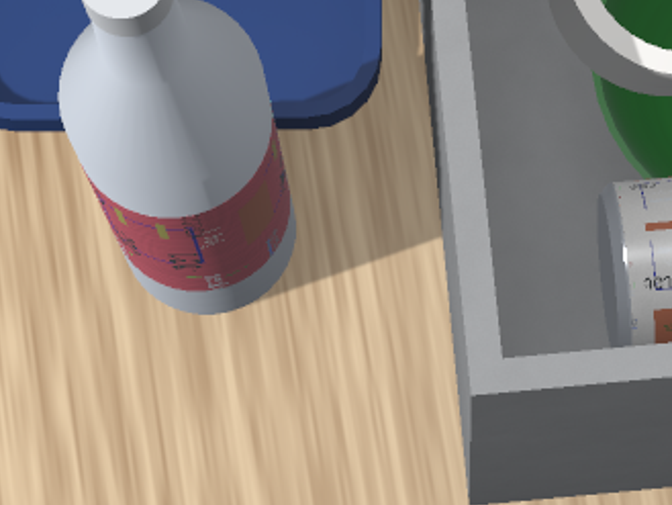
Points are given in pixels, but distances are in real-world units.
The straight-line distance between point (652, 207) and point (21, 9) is 323 millimeters.
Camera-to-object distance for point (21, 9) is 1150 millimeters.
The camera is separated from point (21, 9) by 1150 millimeters.
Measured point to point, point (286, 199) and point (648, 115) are 166 millimeters apart.
